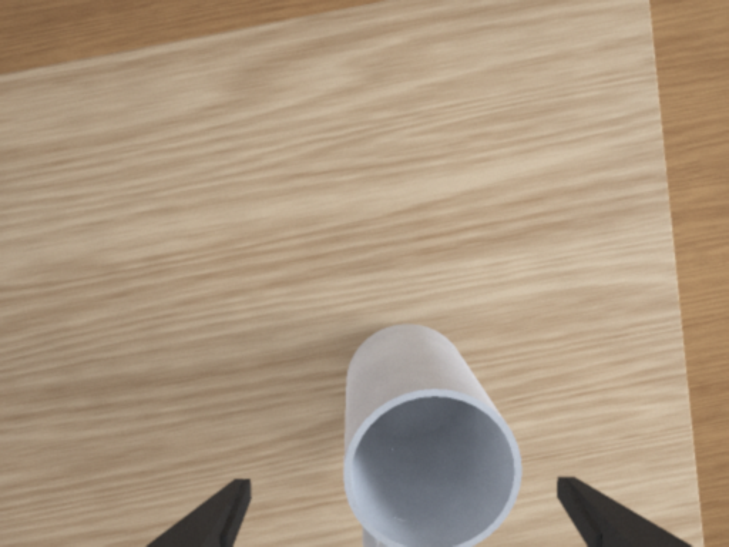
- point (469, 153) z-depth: 31.3 cm
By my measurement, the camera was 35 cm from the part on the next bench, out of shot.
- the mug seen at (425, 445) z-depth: 32 cm
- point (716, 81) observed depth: 109.2 cm
